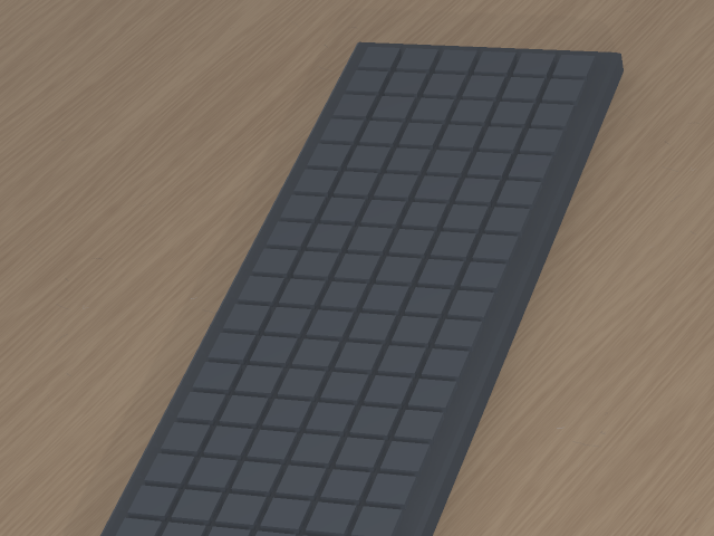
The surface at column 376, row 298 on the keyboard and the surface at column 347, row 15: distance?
0.25 meters
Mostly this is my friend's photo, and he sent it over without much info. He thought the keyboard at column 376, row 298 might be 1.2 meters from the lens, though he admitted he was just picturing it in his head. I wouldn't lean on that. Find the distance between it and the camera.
1.31 meters
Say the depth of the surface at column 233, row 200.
1.41 meters
